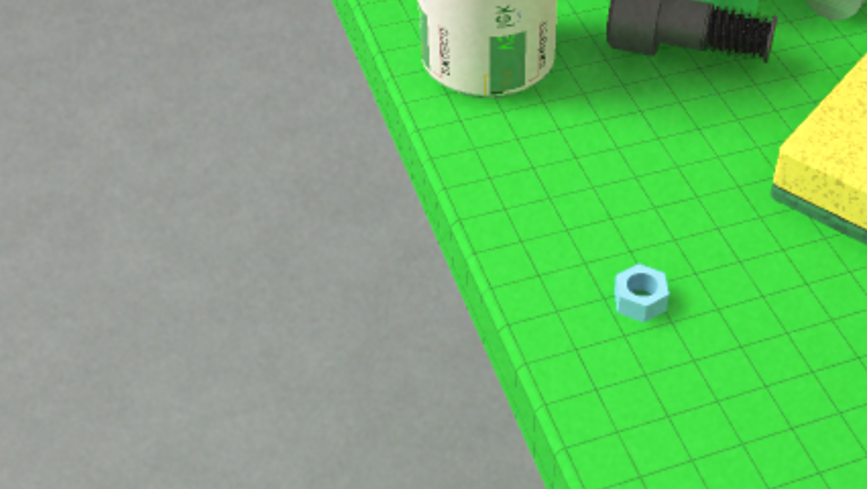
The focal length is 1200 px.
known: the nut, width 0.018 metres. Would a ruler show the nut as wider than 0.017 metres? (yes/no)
yes
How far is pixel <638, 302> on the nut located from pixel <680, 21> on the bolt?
about 0.15 metres
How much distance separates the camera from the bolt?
about 0.513 metres
